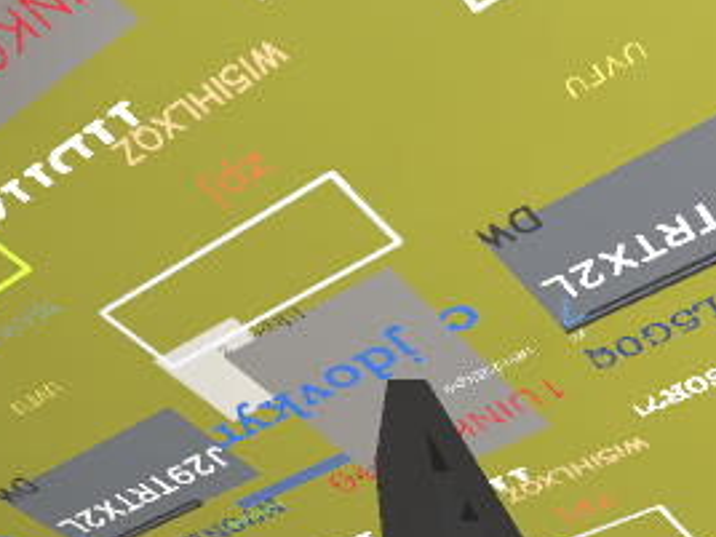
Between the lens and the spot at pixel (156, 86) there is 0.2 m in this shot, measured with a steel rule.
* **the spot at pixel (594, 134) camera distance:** 0.218 m.
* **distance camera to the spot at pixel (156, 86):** 0.2 m.
